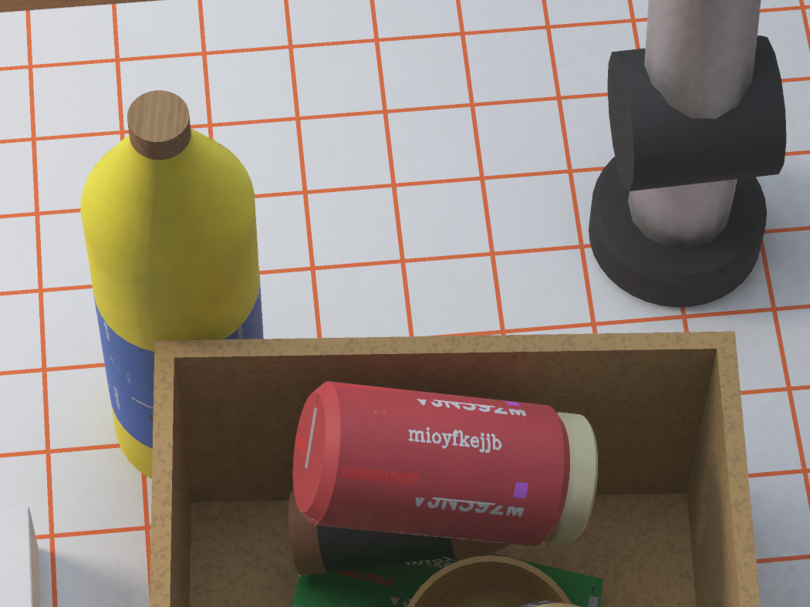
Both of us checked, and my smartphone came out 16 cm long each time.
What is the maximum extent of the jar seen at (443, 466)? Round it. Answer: 15 cm
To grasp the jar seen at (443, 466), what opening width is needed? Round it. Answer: 7 cm
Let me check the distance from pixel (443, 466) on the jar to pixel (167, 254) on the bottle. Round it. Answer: 17 cm
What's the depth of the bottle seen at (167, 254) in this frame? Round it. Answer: 147 cm
